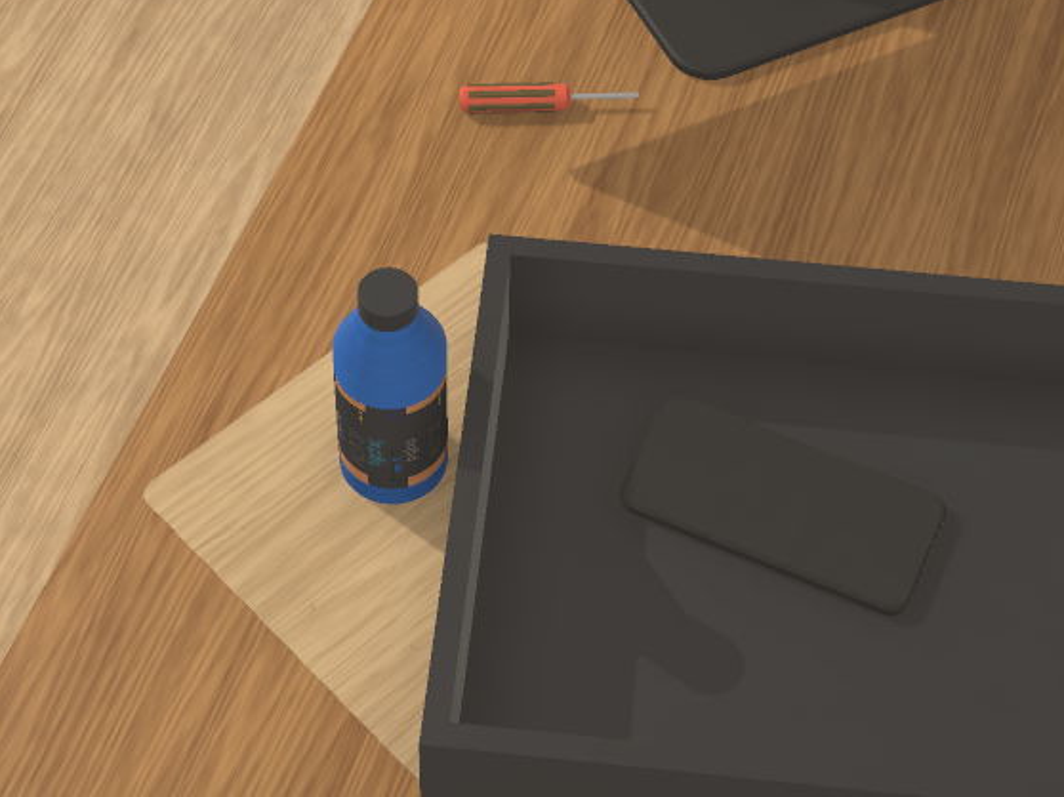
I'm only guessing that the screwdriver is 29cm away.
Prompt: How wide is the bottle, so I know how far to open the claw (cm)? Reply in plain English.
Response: It's about 6cm across.

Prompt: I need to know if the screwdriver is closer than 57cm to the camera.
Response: no

